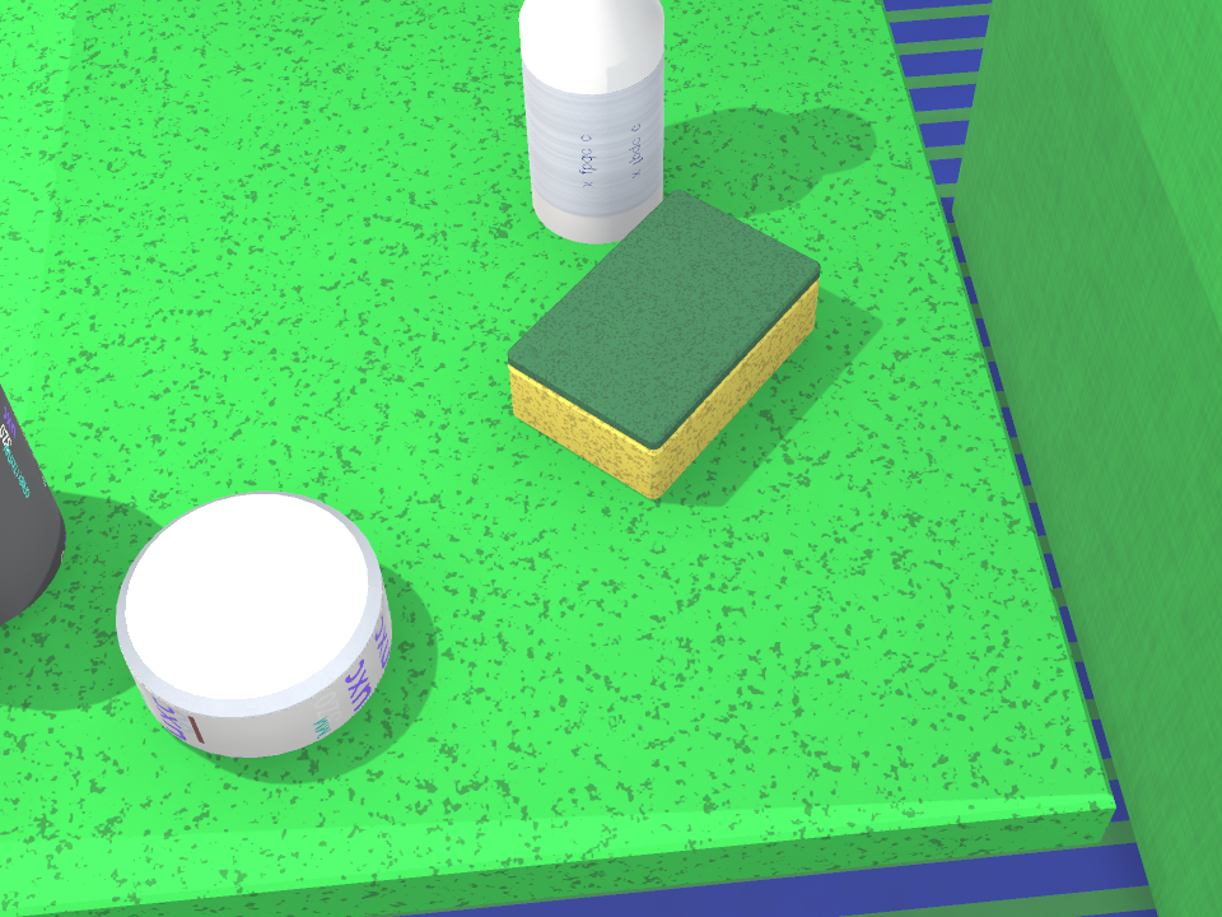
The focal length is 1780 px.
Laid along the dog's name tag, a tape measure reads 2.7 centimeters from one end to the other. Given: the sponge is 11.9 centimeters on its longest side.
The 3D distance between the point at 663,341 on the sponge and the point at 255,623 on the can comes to 19.1 centimeters.
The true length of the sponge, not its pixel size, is 11.9 centimeters.
